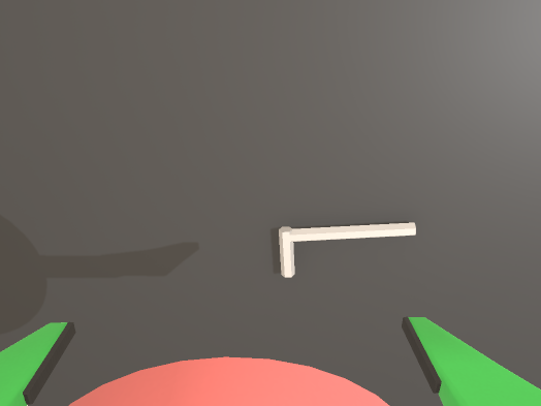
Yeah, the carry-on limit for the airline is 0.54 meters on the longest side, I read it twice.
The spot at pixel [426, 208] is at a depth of 0.206 meters.
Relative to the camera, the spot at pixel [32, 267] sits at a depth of 0.222 meters.
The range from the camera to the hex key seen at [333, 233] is 0.205 meters.
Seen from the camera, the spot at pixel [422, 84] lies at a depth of 0.183 meters.
